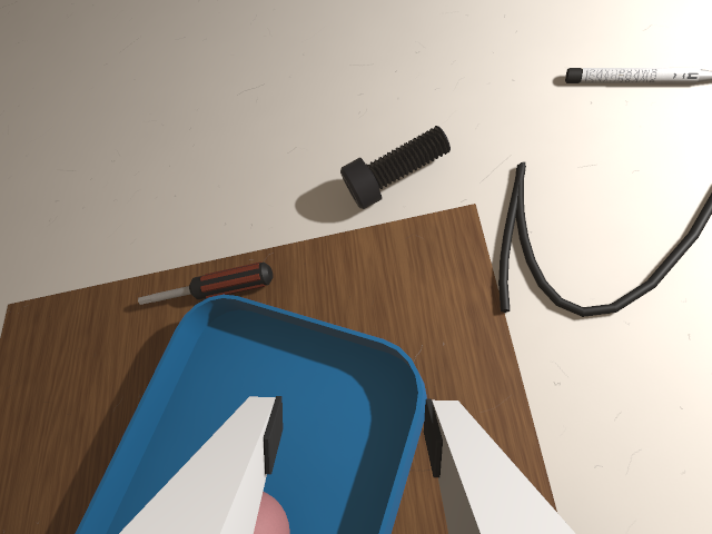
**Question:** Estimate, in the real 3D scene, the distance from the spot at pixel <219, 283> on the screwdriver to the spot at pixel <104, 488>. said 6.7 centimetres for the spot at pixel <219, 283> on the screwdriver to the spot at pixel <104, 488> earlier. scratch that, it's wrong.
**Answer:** It comes to 13 centimetres.

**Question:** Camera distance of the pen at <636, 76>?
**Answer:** Roughly 30.8 centimetres from the viewpoint.

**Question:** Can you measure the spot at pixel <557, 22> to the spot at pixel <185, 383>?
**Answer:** Around 36.3 centimetres, point to point.

